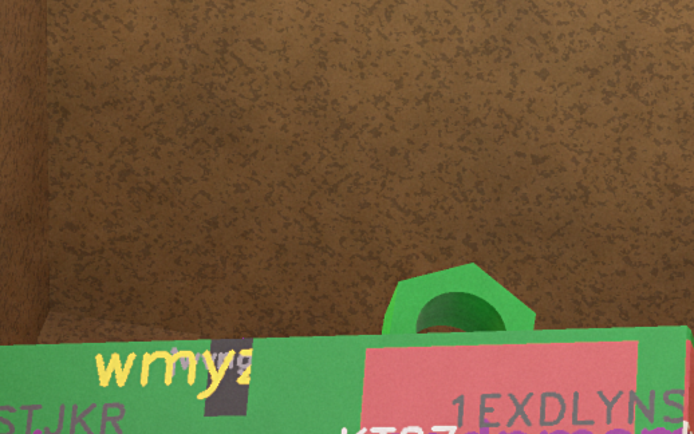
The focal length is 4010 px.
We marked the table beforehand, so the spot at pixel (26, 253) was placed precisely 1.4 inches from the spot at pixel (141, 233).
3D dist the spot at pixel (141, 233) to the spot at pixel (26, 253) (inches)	1.4
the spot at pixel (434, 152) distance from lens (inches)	41.8
